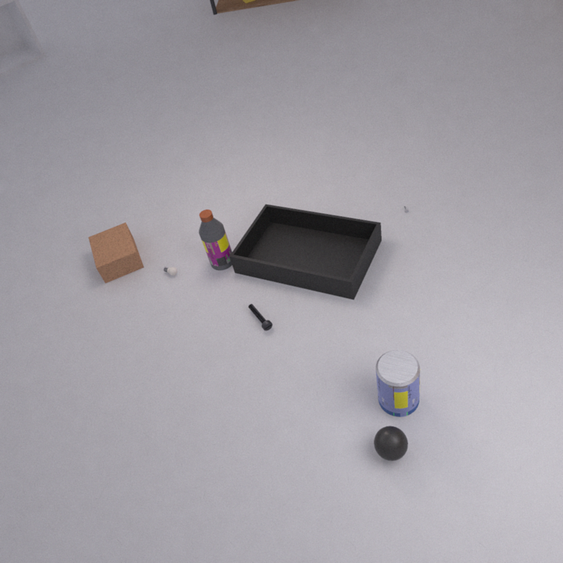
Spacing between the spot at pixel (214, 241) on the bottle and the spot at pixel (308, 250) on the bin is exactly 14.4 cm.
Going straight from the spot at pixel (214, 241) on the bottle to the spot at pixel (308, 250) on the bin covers 14.4 cm.
